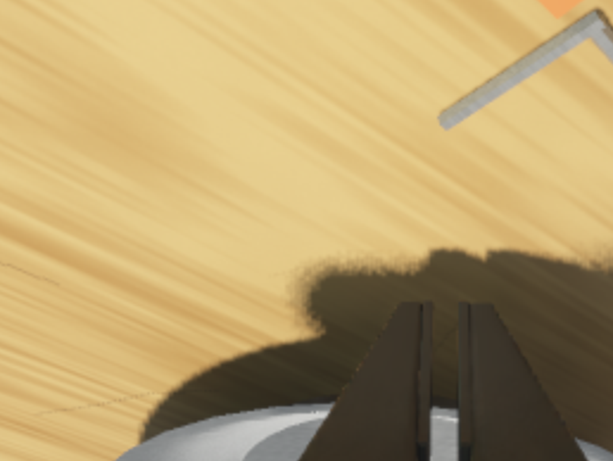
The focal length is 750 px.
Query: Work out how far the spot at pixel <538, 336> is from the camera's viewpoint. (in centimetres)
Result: About 16.2 cm
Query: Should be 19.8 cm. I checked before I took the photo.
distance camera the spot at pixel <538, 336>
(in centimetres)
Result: 19.8 cm
